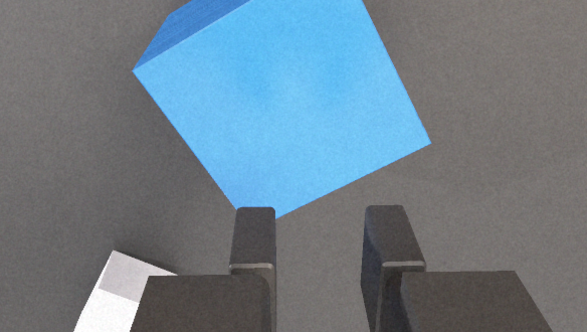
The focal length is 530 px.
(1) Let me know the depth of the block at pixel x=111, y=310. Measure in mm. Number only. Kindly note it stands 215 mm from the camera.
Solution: 215
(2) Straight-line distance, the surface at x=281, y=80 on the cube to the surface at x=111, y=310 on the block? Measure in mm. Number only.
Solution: 134
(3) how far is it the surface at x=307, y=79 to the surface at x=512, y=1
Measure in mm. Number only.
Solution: 95
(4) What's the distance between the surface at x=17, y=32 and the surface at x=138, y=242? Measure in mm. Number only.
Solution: 98
